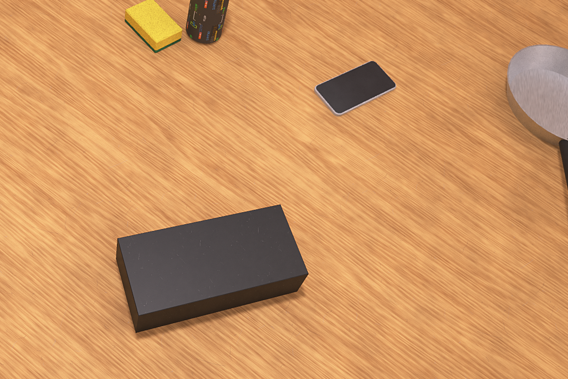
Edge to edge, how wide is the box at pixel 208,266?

Maybe 129 mm.

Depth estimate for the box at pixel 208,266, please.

The camera is 917 mm from the box at pixel 208,266.

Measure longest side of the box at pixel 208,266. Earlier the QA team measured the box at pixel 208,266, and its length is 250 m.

It looks closer to 249 mm, so I'd double-check that 250 m.

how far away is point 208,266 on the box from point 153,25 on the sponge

Roughly 483 mm in a straight line.

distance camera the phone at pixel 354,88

Roughly 1219 mm from the viewpoint.

